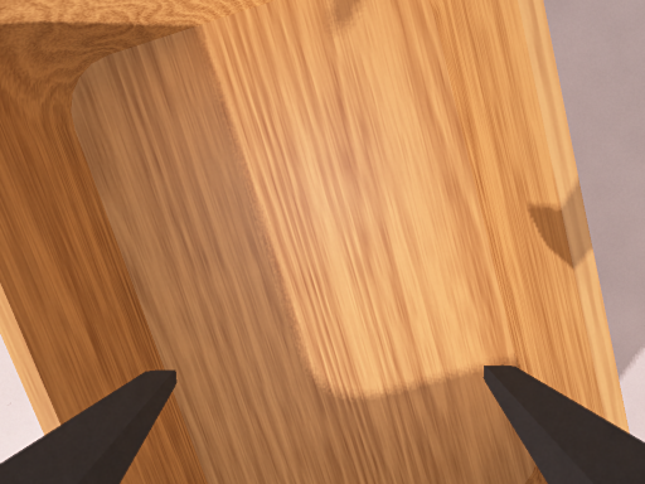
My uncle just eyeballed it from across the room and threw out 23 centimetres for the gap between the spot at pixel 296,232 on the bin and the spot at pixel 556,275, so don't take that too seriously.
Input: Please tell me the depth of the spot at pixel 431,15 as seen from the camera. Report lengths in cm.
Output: 17.9 centimetres.
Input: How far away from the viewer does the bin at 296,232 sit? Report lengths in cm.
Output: 19.4 centimetres.
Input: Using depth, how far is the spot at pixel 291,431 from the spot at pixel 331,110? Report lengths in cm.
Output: 14.8 centimetres.
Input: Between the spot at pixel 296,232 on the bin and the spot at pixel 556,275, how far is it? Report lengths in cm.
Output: 10.2 centimetres.
